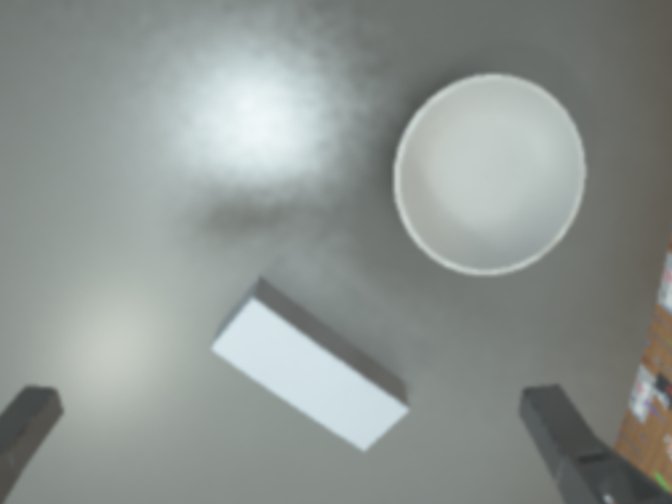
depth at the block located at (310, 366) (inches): 12.4
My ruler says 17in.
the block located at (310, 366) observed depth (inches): 17
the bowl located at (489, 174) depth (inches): 16.9
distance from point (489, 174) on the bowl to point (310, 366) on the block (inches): 8.7
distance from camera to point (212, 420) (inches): 20
